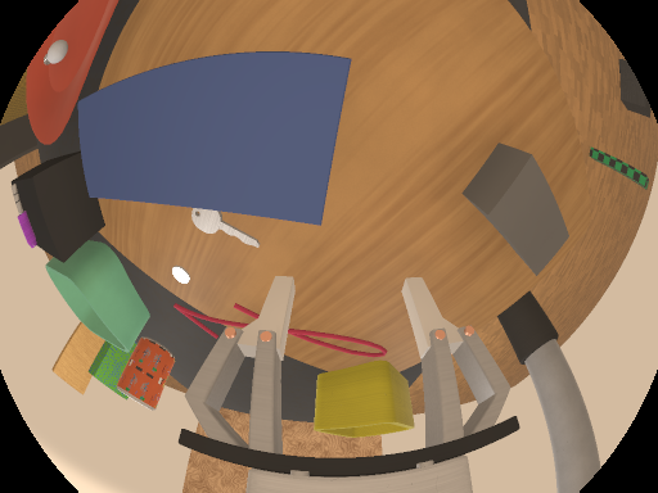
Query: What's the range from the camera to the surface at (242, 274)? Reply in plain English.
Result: The distance between the lens and the surface at (242, 274) is 153 mm.
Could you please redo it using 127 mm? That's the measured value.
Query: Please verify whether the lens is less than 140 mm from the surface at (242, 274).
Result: yes
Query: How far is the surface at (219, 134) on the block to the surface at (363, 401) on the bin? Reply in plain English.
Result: The 3D distance between the surface at (219, 134) on the block and the surface at (363, 401) on the bin comes to 206 mm.
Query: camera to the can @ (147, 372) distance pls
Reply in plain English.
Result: The camera depth at the can @ (147, 372) is 172 mm.
